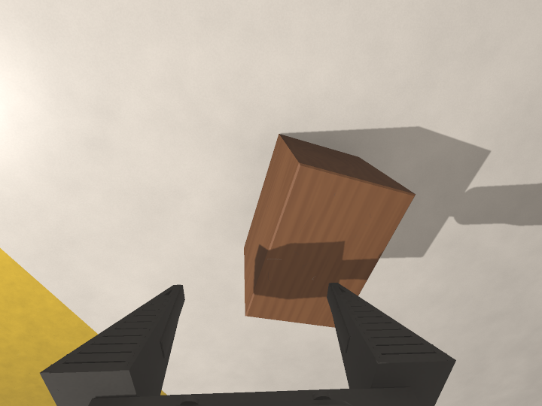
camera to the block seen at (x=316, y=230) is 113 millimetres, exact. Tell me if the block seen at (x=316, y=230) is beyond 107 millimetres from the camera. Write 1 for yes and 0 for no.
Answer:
1
